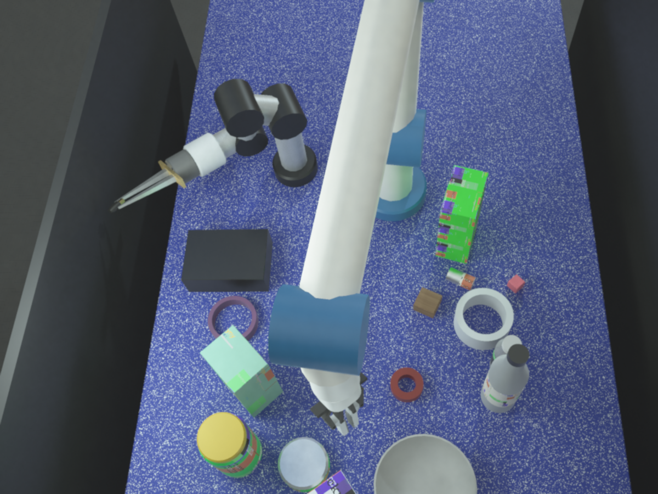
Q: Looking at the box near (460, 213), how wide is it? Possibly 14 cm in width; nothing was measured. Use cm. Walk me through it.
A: Distance from the camera: about 116.9 cm
Edge pixels: (440, 209), (478, 218)
Size in pixels = sqrt((478 - 440)^2 + (218 - 209)^2) = 39 px
Focal length: about 690 px
True size = distance from the camera * size in pixels / focal length = 116.9 * 39 / 690 = 6.6 cm
